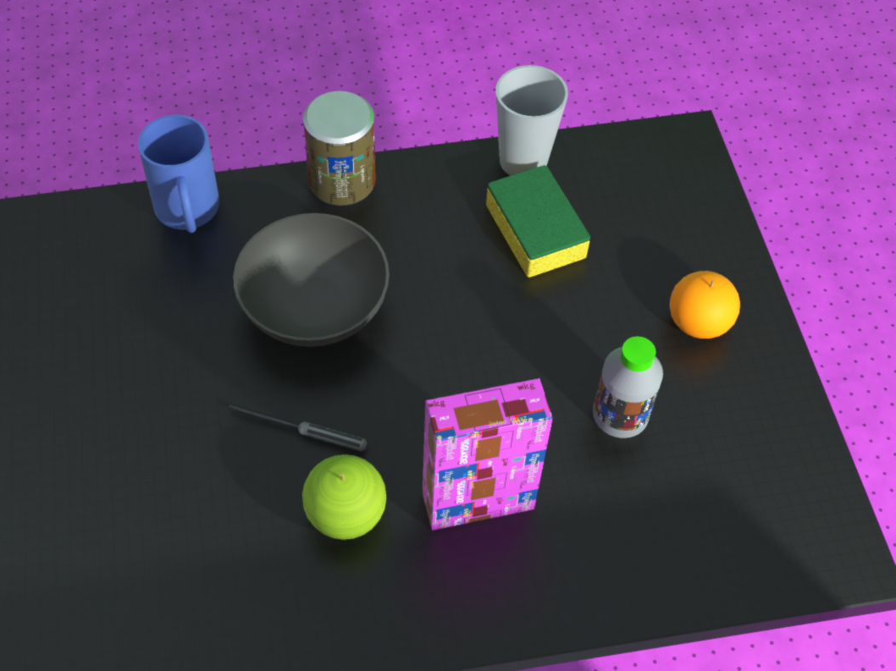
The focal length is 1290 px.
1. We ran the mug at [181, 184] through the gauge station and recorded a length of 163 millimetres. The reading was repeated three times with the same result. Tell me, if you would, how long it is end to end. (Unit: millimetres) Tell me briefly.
The true length of the mug at [181, 184], not its pixel size, is 163 millimetres.
